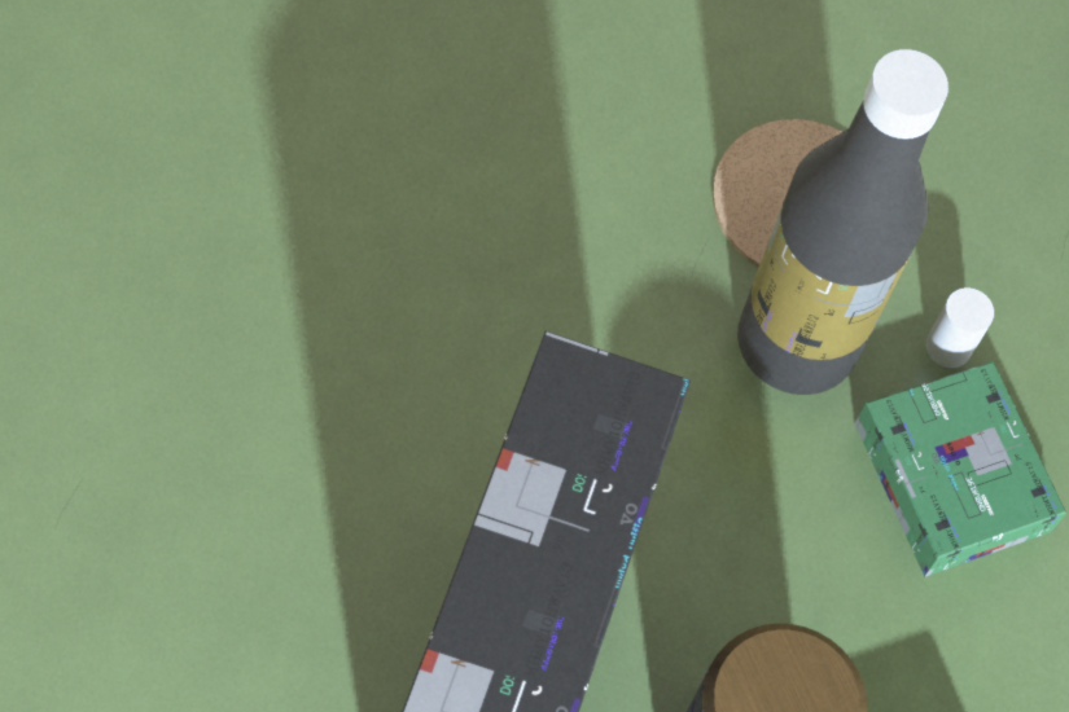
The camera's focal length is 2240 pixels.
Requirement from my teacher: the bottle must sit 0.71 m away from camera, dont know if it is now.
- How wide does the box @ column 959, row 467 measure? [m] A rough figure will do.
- 0.07 m
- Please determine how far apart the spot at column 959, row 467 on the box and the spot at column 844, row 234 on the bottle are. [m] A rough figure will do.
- 0.15 m
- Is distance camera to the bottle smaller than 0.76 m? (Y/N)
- N
